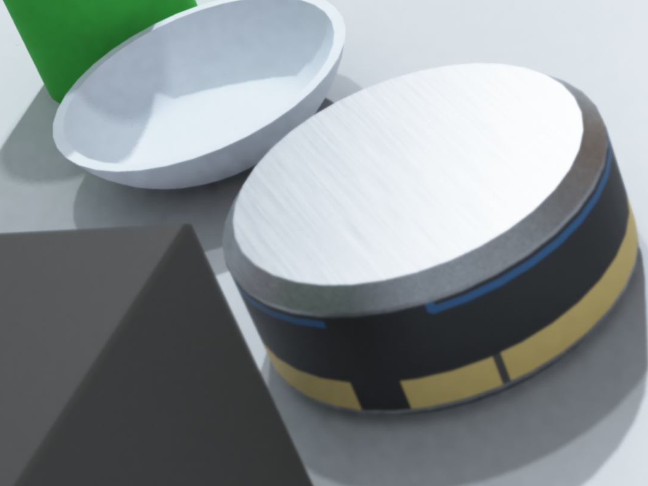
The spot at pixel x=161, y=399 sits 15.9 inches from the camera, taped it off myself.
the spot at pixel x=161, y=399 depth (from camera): 15.9 inches
